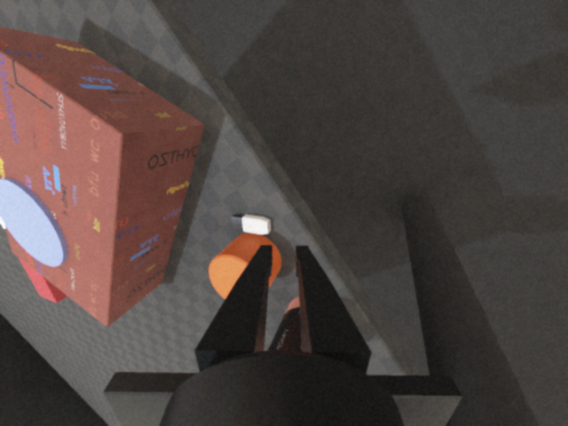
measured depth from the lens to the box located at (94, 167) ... 15 cm
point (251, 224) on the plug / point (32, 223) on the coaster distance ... 19 cm
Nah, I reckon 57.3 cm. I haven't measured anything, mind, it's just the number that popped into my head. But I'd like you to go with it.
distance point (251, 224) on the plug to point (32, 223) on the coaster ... 19 cm
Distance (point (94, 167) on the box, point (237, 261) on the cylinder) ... 11.2 cm
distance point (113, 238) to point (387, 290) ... 97.9 cm
